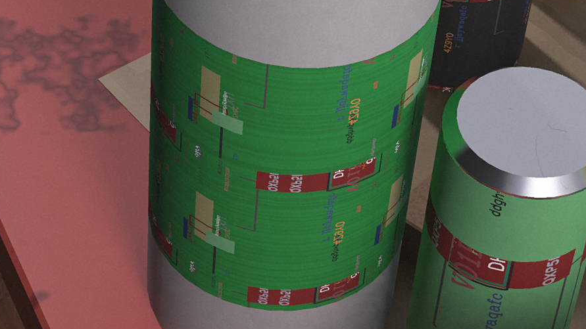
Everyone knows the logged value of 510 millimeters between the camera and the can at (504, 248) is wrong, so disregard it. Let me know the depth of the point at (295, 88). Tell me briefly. The camera is separated from the point at (295, 88) by 621 millimeters.
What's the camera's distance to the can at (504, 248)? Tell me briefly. The z-distance from the camera to the can at (504, 248) is 640 millimeters.
